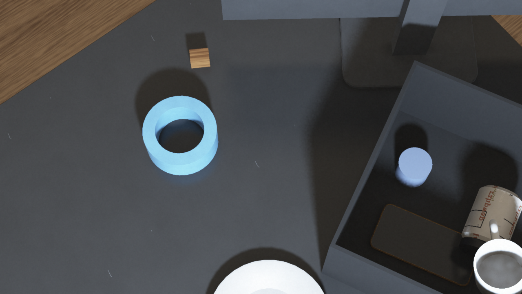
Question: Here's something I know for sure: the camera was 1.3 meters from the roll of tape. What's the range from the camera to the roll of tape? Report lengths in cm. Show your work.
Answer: Distance from the camera ≈ 130.0 cm (from the question)
So the depth is 130.0 cm.
